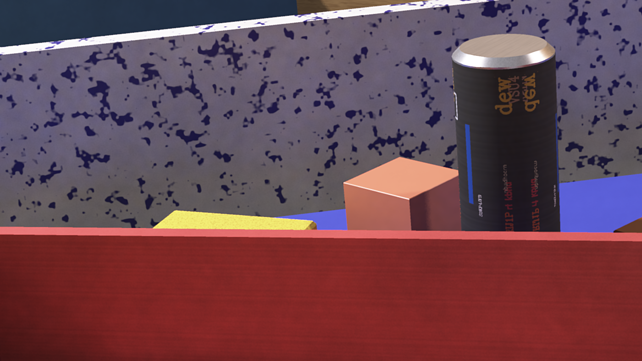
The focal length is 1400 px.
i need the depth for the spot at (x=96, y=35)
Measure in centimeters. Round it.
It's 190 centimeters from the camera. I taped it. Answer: 190 centimeters
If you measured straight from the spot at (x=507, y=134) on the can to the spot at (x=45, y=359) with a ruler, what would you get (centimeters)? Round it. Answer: 25 centimeters
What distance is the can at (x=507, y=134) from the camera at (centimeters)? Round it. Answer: 67 centimeters
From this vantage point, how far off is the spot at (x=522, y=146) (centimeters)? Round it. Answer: 67 centimeters
